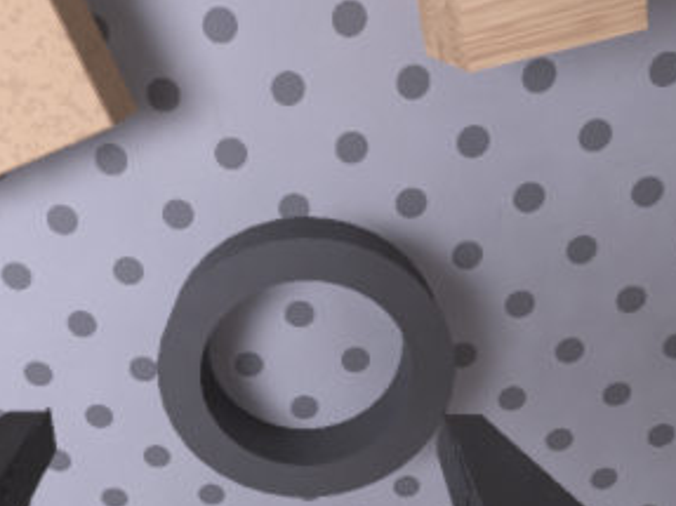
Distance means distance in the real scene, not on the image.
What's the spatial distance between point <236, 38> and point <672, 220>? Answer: Roughly 16.7 centimeters.
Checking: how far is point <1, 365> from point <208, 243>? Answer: Roughly 9.9 centimeters.
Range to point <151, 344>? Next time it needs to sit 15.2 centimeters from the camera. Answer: Roughly 25.7 centimeters.
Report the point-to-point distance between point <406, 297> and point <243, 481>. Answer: Roughly 9.6 centimeters.
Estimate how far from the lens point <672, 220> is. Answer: Roughly 25.3 centimeters.
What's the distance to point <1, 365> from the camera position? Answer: Roughly 25.6 centimeters.
